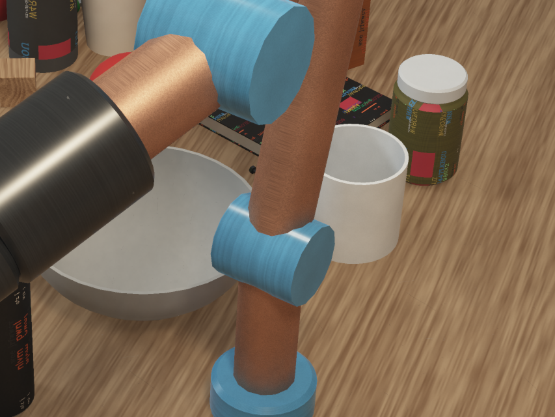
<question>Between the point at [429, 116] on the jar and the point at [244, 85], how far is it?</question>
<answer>Approximately 27.1 in.</answer>
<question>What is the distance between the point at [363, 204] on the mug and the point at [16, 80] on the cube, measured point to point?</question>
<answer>Straight line: 14.6 in.</answer>
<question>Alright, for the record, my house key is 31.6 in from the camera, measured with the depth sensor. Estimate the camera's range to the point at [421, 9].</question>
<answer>Looks like 68.8 in.</answer>
